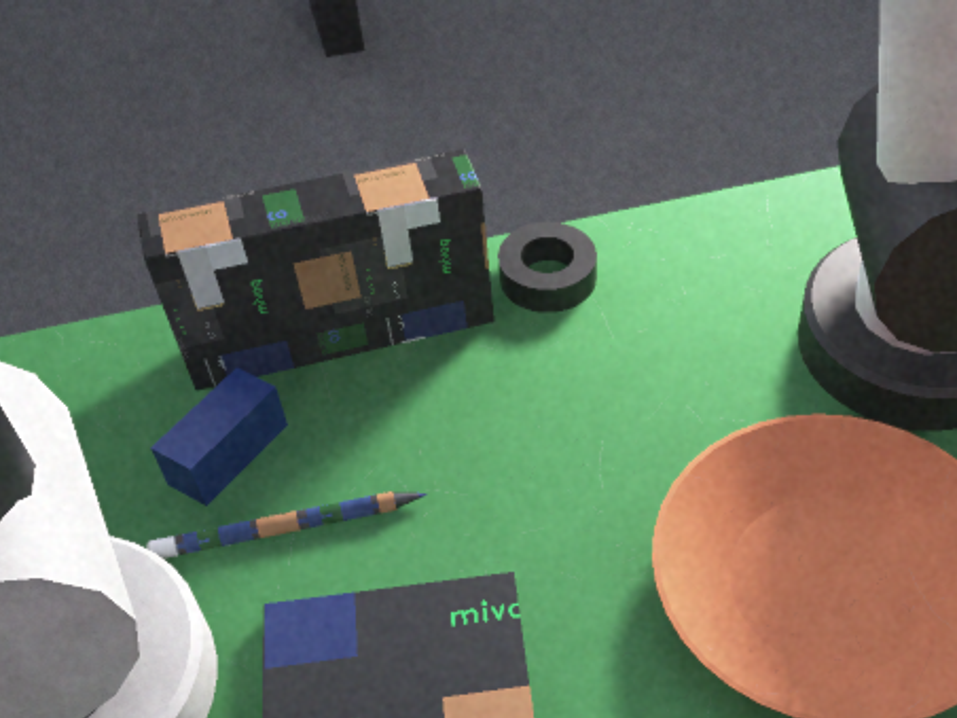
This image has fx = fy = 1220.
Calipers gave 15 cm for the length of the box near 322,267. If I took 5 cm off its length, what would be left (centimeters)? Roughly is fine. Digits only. 10
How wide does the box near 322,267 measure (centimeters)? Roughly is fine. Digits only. 9
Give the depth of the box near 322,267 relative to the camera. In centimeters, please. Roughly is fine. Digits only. 56
